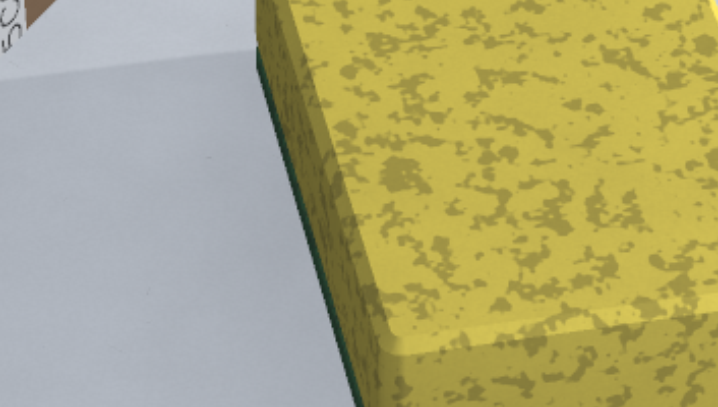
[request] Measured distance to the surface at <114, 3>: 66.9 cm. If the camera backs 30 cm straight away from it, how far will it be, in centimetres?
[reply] 96.9 cm
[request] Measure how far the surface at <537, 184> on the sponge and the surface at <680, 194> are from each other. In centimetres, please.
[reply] roughly 2.3 cm
